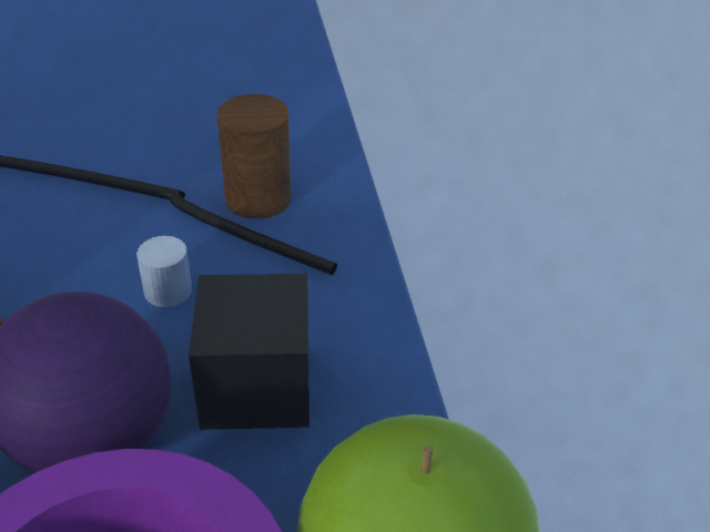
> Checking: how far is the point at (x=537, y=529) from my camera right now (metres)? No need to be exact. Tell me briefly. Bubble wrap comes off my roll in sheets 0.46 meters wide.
Looks like 0.27 meters.
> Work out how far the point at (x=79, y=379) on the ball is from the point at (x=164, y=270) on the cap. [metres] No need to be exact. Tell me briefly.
~0.1 meters
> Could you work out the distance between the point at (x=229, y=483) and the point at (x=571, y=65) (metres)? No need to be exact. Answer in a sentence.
I get 2.26 meters.
